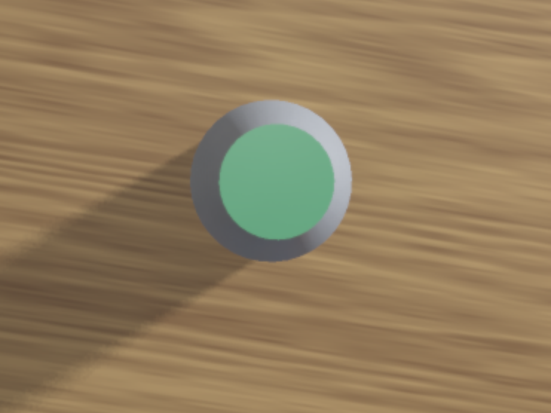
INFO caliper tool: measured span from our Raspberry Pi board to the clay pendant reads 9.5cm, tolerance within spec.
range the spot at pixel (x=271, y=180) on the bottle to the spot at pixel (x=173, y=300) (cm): 12
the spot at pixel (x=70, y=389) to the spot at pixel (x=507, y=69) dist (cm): 20.3
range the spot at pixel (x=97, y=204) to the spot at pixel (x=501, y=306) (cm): 15.7
